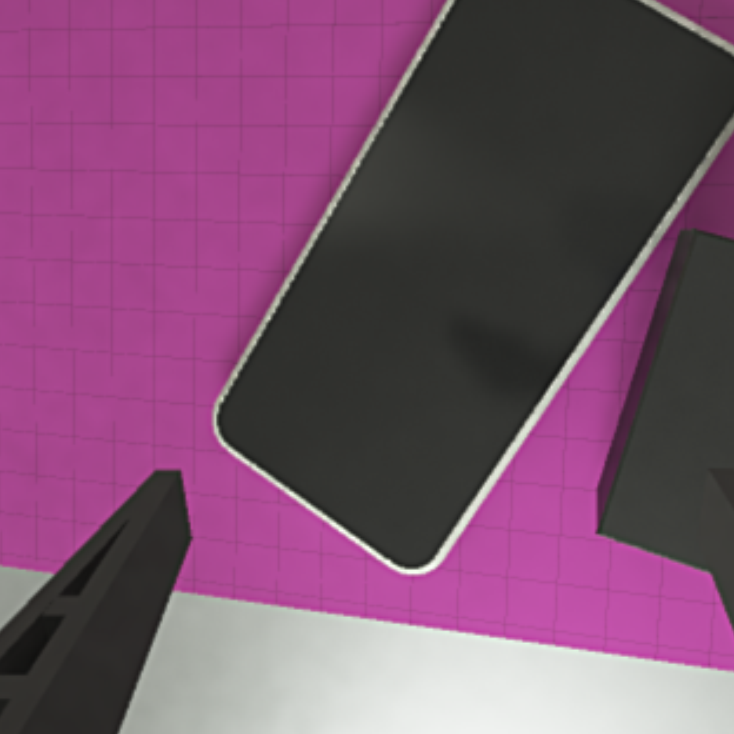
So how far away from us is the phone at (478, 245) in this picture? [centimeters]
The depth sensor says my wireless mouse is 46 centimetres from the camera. 19 centimetres
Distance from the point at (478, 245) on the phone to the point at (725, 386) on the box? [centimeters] 7 centimetres
